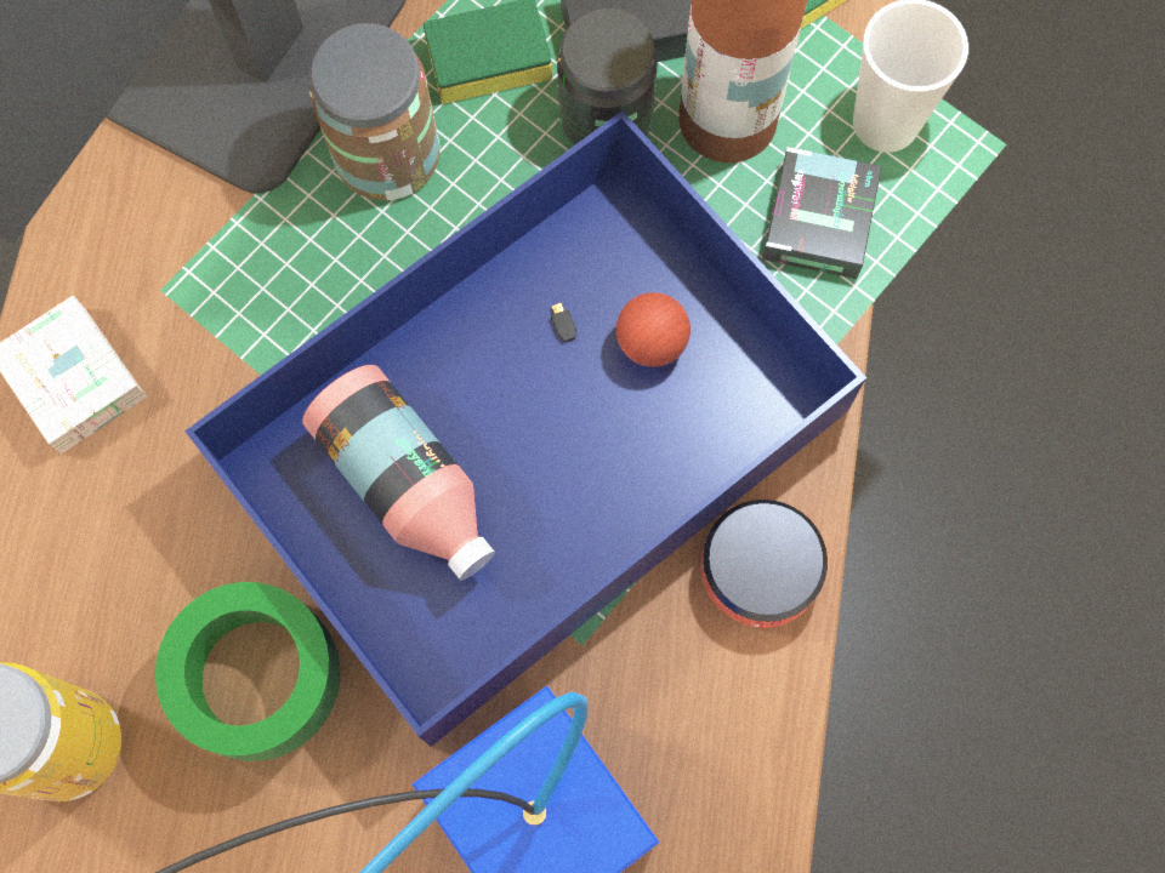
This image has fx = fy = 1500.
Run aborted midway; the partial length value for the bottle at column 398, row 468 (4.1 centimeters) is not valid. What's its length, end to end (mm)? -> 161 millimeters
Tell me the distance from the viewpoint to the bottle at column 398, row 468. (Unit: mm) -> 1004 millimeters
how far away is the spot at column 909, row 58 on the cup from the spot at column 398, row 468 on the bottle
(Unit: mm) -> 485 millimeters
